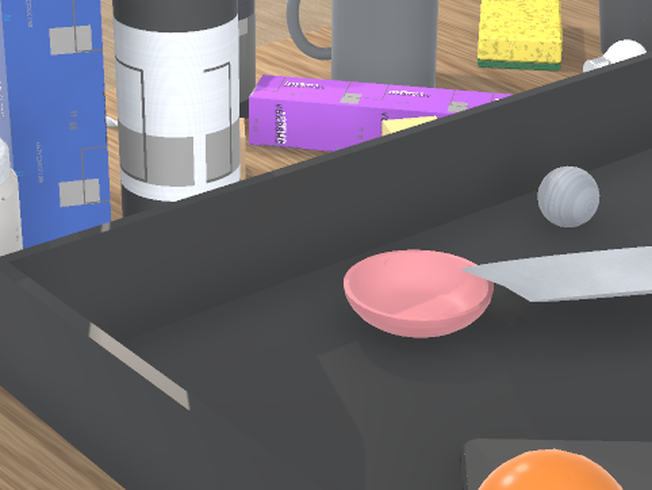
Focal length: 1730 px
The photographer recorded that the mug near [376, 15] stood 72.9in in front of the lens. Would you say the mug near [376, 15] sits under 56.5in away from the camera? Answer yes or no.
no

